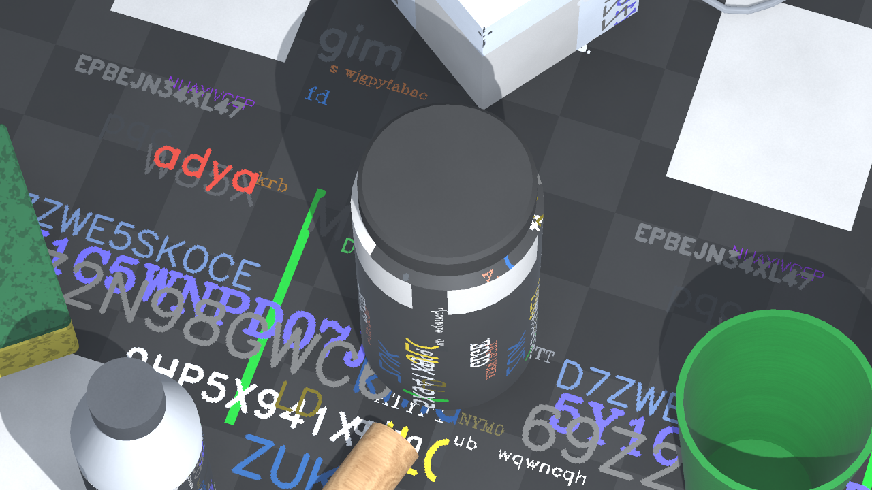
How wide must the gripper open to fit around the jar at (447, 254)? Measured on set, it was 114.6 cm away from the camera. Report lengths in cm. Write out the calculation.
Depth = 114.6 cm, as given
Edges: (356, 263), (540, 248)
Size in pixels = sqrt((540 - 356)^2 + (263 - 248)^2) = 185 px
Focal length ≈ 2850 px
Physical size = depth * size in pixels / focal length = 114.6 * 185 / 2850 = 7.4 cm
